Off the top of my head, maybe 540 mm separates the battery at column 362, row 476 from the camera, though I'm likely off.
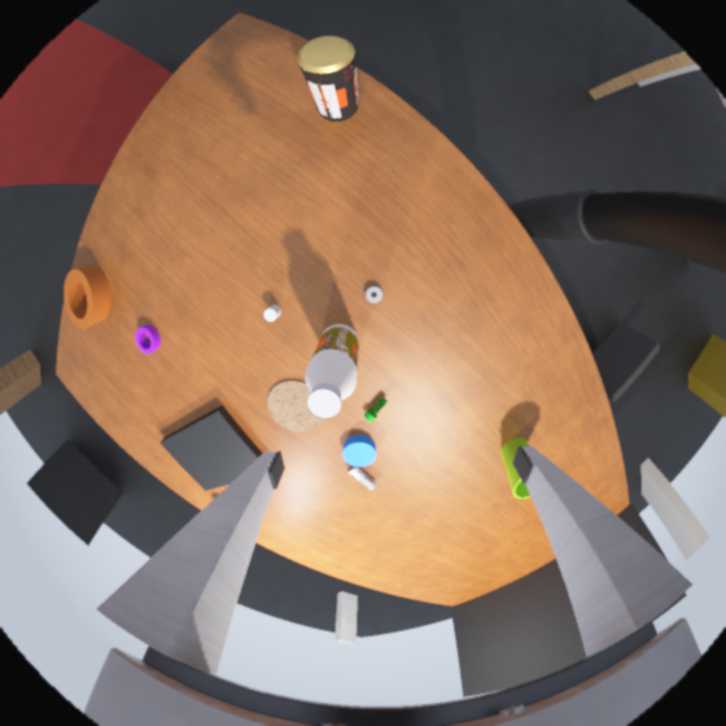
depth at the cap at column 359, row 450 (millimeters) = 453
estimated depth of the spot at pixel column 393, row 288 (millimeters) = 362
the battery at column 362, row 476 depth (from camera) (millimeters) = 487
